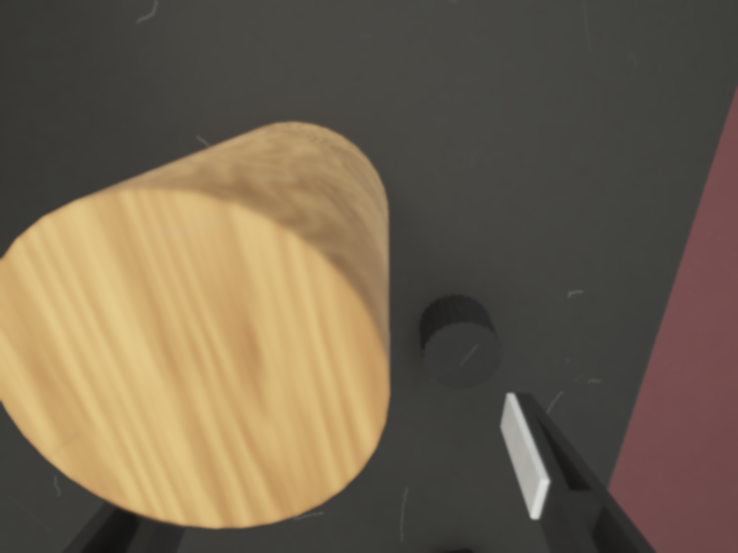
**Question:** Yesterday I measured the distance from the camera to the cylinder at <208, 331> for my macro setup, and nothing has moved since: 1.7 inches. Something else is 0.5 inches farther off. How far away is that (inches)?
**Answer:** 2.2 inches

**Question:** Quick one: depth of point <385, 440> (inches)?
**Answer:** 5 inches

